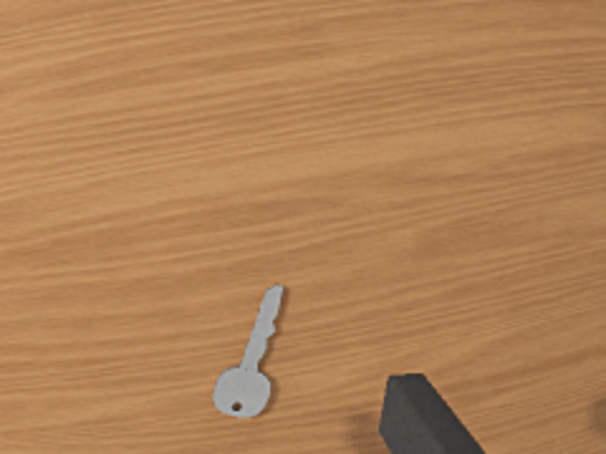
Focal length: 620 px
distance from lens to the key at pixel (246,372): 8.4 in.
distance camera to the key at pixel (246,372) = 8.4 in
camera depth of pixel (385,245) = 8.5 in
